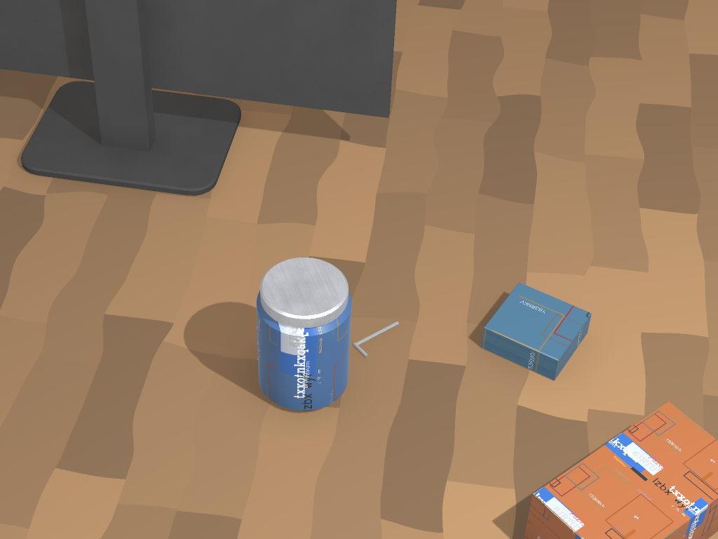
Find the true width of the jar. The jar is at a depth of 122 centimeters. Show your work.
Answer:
Depth ≈ 122.0 cm (from the question)
Opposite edges: (257, 334), (350, 334)
Apparent size = 350 - 257 = 93 px
Focal length ≈ 1370 px
Physical size = depth × apparent size / focal length = 122.0 × 93 / 1370 = 8.3 cm
